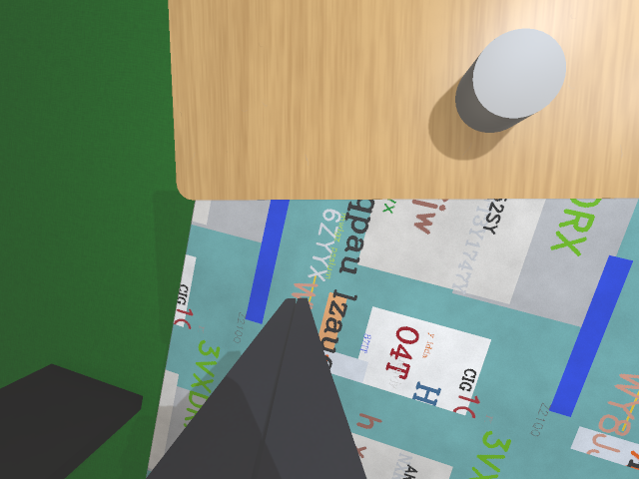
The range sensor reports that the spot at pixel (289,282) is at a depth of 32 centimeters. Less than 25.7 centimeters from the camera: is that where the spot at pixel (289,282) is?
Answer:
no
